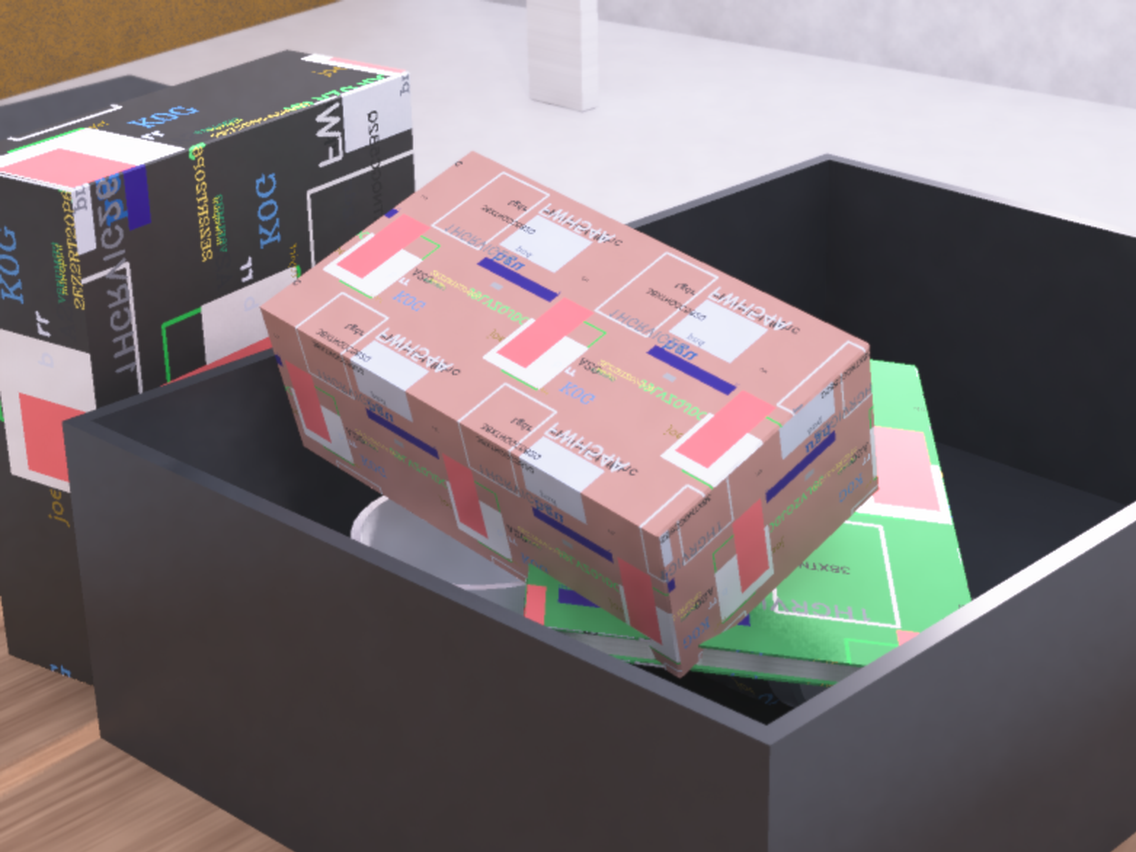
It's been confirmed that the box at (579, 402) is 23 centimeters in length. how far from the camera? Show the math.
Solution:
Physical size = 23.0 cm (your figure)
Edges: (344, 245), (823, 541)
Size in the image = √((823 - 344)² + (541 - 245)²) = 563 px
Focal length ≈ 2290 px
Distance from the camera = focal length · physical size / size in the image = 2290 · 23.0 / 563 = 93.6 cm
